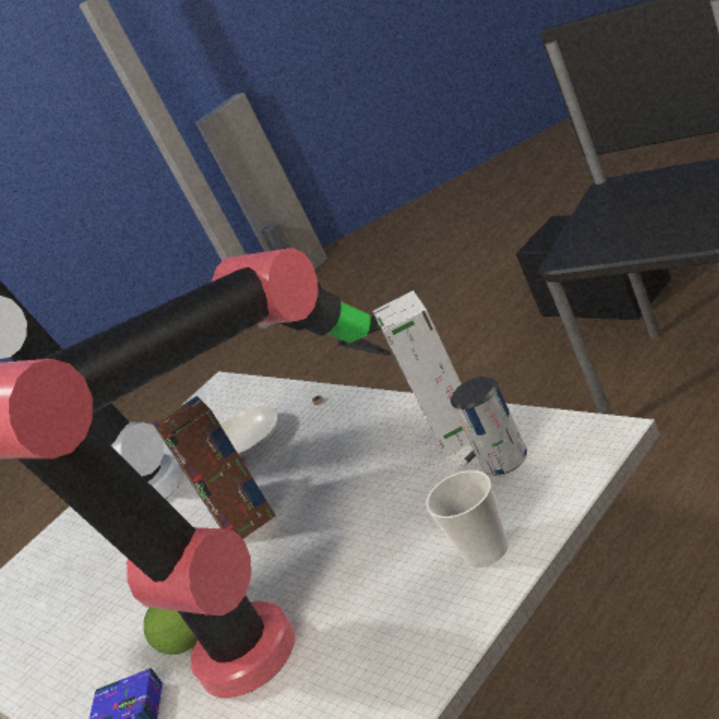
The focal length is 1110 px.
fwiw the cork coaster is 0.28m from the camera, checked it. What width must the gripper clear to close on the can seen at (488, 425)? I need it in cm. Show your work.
Depth ≈ 145.6 cm
Edge pixels: (467, 436), (511, 416)
Span in pixels = √((511 - 467)² + (436 - 416)²) = 48 px
Real span = depth × span in pixels / focal length = 145.6 × 48 / 1110 = 6.3 cm
